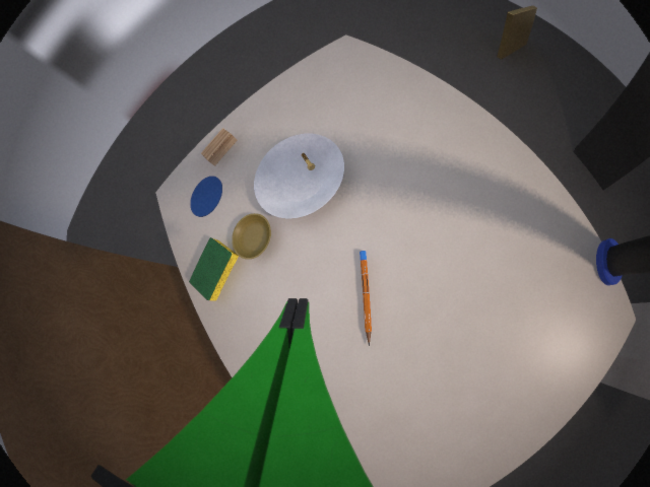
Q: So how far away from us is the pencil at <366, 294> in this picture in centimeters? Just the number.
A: 34.5
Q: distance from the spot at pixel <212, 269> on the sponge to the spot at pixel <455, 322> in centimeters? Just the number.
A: 42.5
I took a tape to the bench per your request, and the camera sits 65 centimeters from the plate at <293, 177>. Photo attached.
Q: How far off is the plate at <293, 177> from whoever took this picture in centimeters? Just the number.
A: 65
